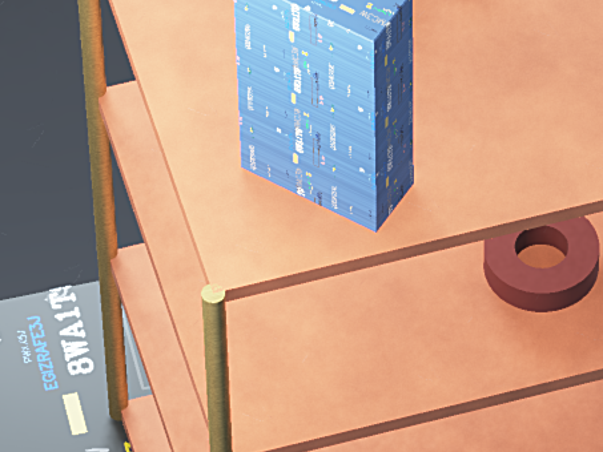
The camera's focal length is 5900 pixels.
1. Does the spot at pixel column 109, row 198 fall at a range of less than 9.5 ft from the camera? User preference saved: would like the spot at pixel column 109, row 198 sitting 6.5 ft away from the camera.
Nope
